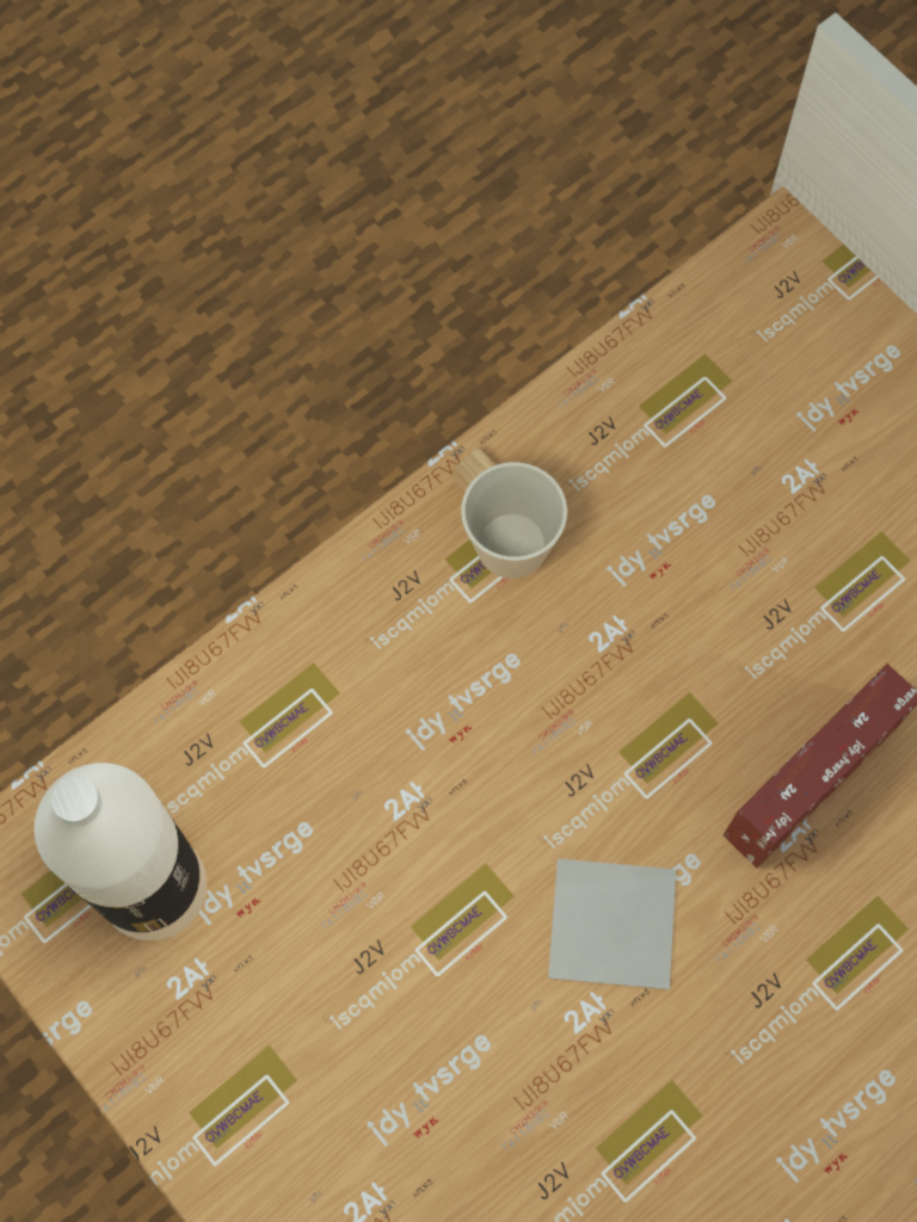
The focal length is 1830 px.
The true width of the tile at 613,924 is 0.1 m.
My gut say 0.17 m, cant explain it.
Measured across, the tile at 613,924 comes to 0.1 m.
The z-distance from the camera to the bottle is 1.25 m.
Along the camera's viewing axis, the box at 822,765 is 1.43 m out.
